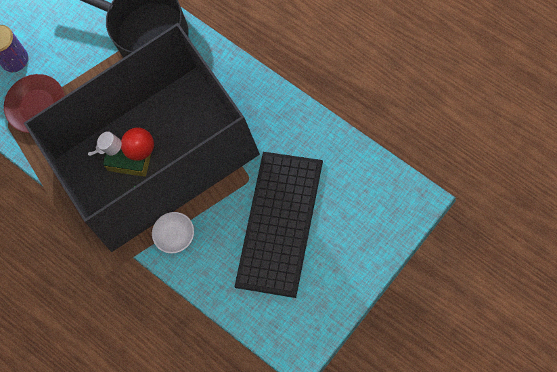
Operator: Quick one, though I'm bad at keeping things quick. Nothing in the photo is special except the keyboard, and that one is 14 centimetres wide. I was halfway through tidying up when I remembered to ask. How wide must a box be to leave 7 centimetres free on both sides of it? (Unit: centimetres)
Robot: 28 centimetres
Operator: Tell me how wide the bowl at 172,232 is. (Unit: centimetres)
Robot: 10 centimetres
